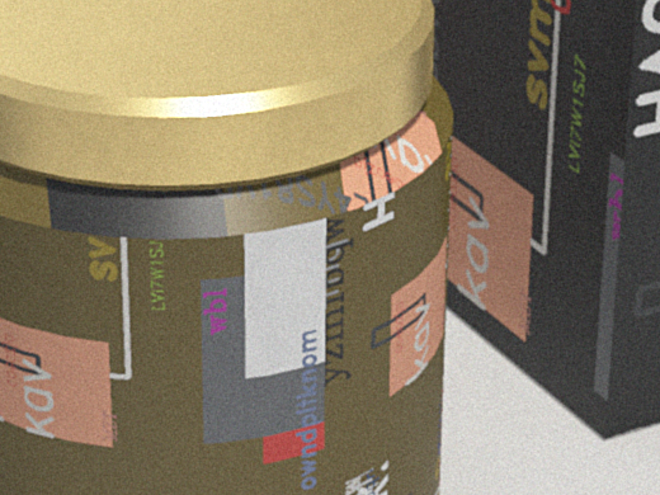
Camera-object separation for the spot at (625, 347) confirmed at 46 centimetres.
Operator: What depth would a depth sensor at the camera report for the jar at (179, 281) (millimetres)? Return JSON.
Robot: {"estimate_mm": 365}
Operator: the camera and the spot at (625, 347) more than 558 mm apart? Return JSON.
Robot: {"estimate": false}
